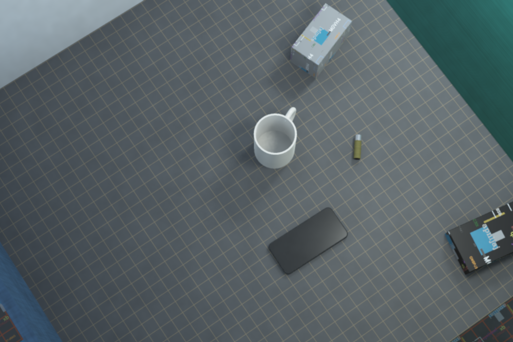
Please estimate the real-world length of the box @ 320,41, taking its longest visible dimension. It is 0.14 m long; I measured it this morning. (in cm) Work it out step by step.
True size = 14.0 cm (given)
Answer: 14.0 cm
